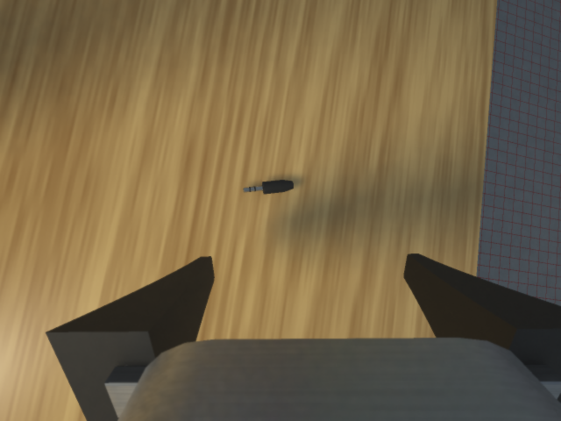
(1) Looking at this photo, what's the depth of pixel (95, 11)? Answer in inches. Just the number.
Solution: 6.7
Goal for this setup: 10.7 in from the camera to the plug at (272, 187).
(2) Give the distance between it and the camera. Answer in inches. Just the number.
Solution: 6.9
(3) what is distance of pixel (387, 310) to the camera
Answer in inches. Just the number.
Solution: 7.7
